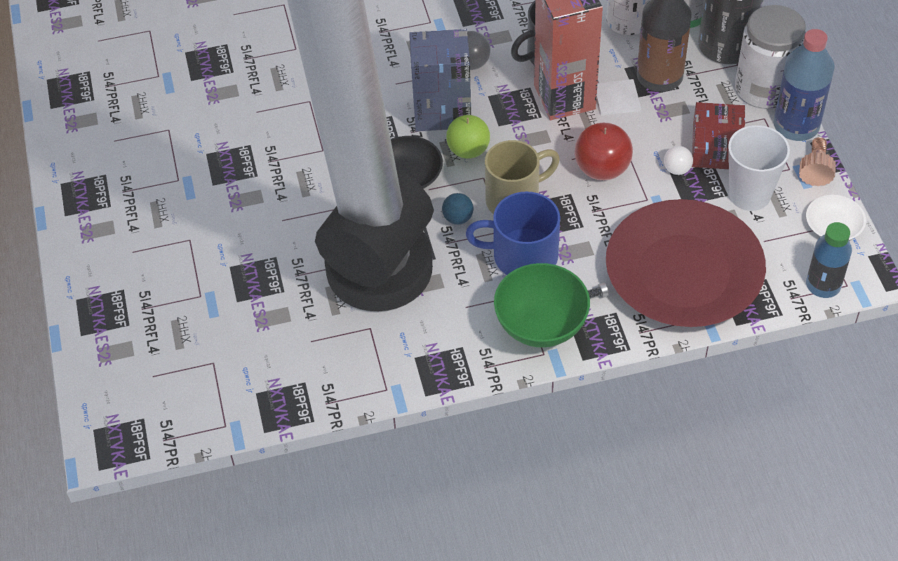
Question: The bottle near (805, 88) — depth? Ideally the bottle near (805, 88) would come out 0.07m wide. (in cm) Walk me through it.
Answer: Real size ≈ 6.4 cm
Edges: (782, 79), (828, 90)
Size in pixels = √((828 − 782)² + (90 − 79)²) = 47 px
Focal length ≈ 1580 px
Distance from the camera = focal length × real size ÷ size in pixels = 1580 × 6.4 ÷ 47 = 215.1 cm
